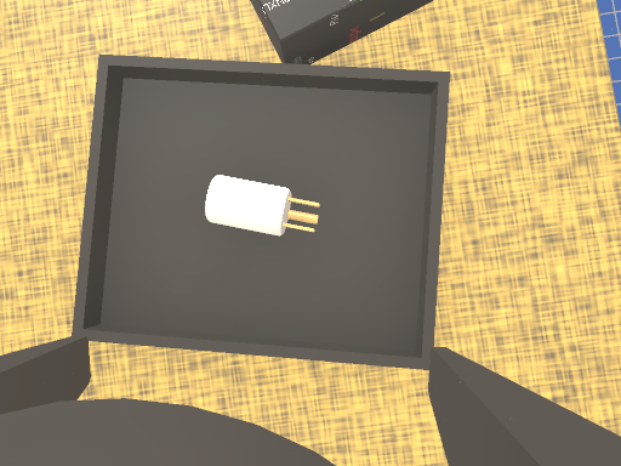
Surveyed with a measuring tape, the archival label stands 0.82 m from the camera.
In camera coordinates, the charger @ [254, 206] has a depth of 0.23 m.
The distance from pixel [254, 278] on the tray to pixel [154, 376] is 0.08 m.
